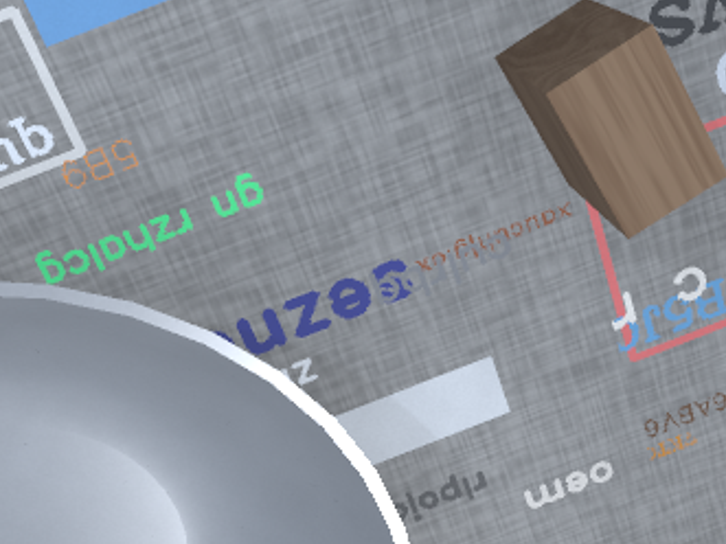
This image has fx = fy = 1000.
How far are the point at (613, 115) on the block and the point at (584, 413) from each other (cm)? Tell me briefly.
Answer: Around 9.7 cm.
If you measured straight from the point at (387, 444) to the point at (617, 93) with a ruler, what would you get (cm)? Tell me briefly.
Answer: Somewhere around 11.1 cm.
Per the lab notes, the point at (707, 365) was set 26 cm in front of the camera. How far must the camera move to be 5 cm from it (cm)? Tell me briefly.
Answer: That would be 21 cm.
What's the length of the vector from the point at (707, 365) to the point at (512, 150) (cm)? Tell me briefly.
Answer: 8.2 cm
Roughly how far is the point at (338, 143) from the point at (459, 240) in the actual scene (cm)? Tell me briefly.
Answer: It comes to 3.8 cm.
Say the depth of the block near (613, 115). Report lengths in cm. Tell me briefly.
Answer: The depth is 19.1 cm.
